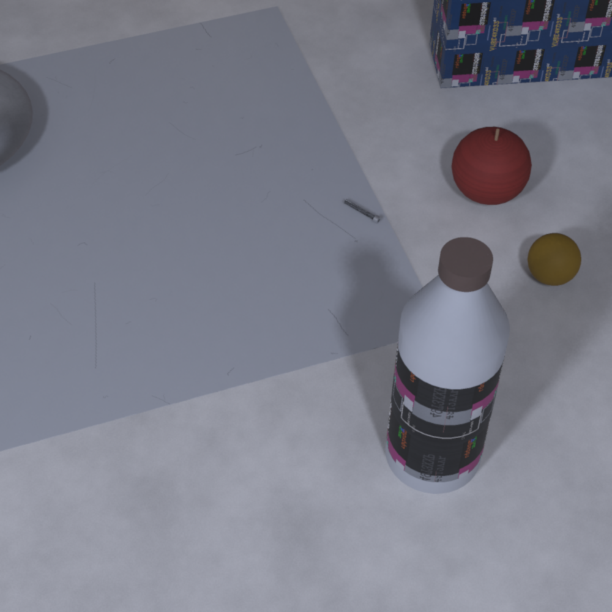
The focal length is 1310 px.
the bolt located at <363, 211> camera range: 103 centimetres
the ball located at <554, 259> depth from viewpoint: 96 centimetres
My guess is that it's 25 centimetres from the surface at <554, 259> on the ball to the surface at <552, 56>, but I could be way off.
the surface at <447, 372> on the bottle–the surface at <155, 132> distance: 42 centimetres
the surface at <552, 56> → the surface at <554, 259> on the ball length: 23 centimetres
